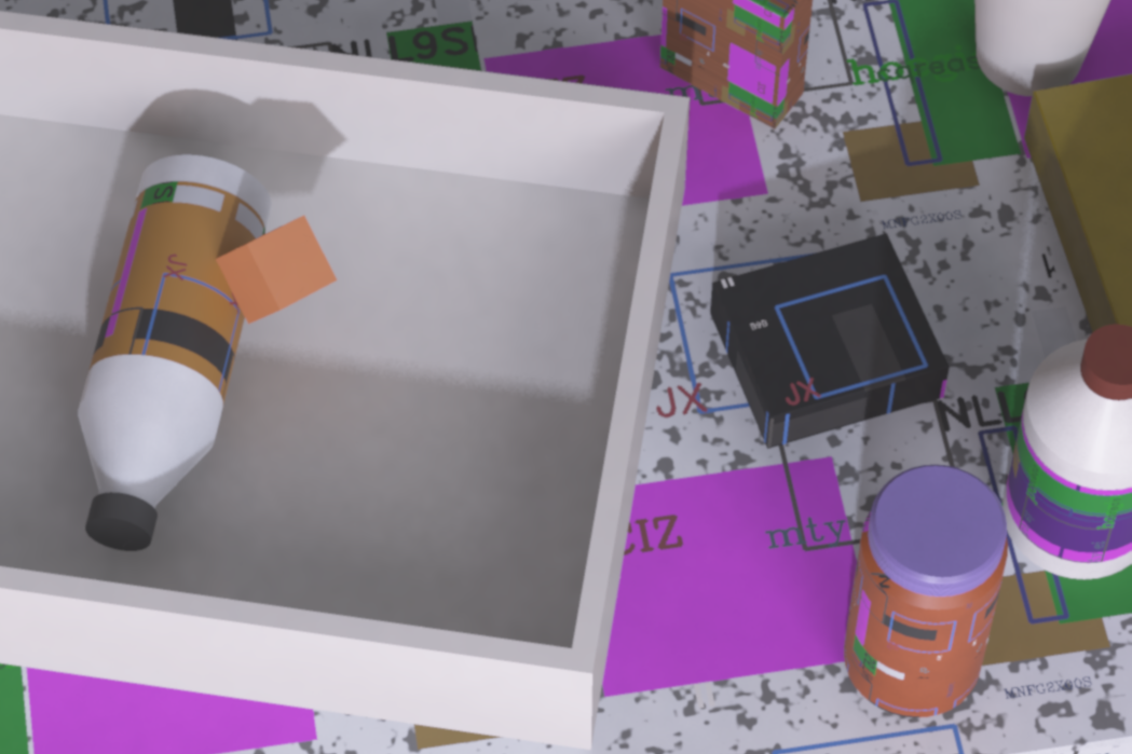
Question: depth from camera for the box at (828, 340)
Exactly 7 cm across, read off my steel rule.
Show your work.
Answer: Actual span ≈ 7.0 cm (as stated)
Endpoints: (732, 367), (923, 312)
Span in pixels = sqrt((923 - 732)^2 + (367 - 312)^2) = 199 px
Focal length ≈ 3360 px
Distance from the camera = focal length * actual span / span in pixels = 3360 * 7.0 / 199 = 118.2 cm
